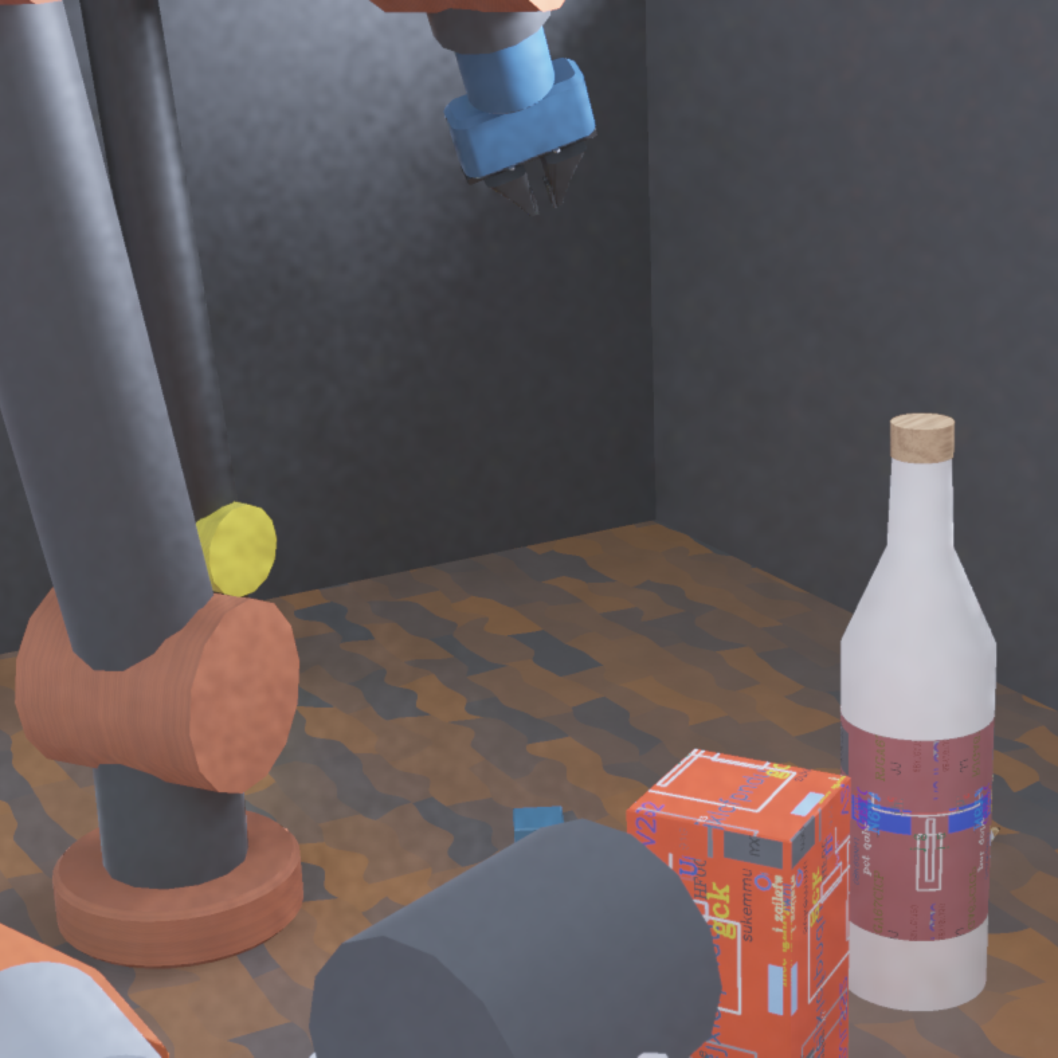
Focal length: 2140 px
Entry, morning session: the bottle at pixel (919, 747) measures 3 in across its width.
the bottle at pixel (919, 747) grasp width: 3 in
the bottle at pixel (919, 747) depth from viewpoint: 42 in
